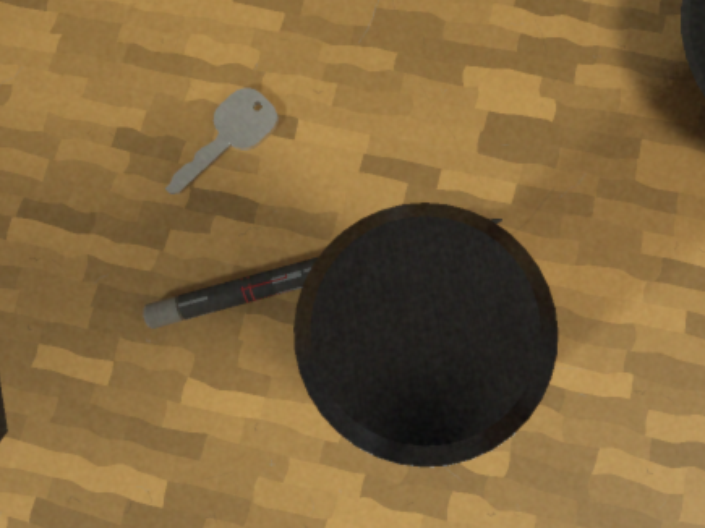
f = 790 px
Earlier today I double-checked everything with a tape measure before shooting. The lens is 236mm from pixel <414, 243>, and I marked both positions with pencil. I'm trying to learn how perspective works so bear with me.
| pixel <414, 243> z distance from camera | 236mm. |
